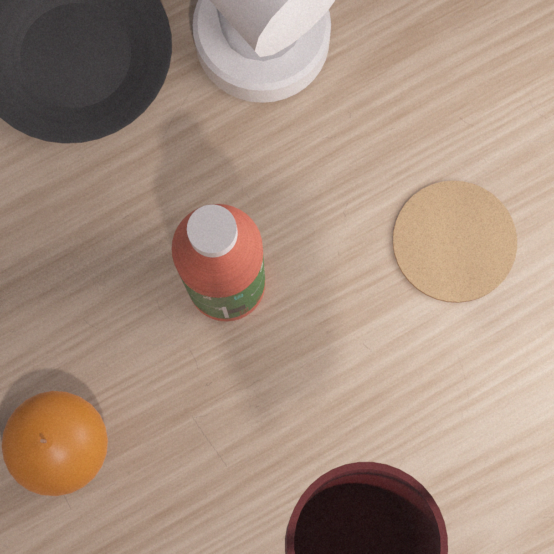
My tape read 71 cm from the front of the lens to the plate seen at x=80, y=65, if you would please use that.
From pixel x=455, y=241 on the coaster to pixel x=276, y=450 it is 17 cm.
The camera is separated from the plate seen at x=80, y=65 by 71 cm.
